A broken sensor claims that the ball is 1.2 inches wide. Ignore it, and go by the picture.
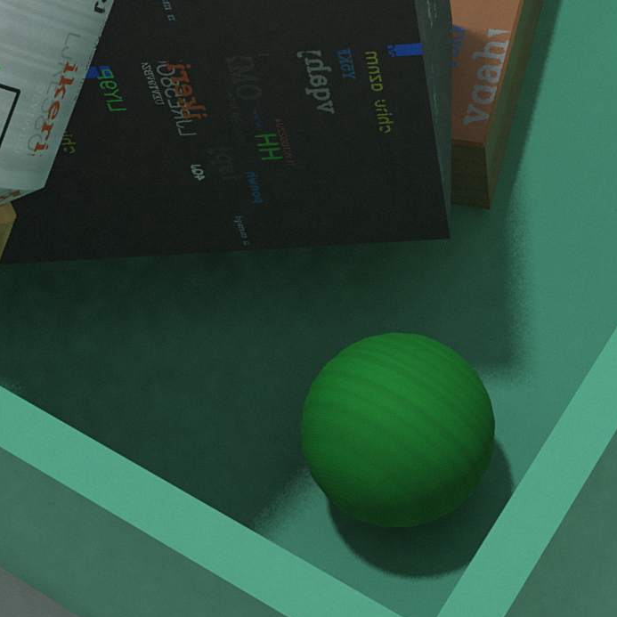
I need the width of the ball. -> 1.5 inches.
